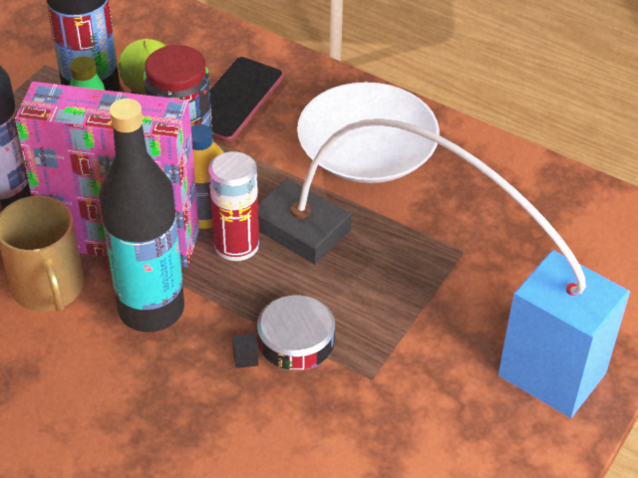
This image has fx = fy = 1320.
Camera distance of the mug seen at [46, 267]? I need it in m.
It's 1.42 m away.
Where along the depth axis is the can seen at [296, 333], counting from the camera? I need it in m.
That's 1.43 m.
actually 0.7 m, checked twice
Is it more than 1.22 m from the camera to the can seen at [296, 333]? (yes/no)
no
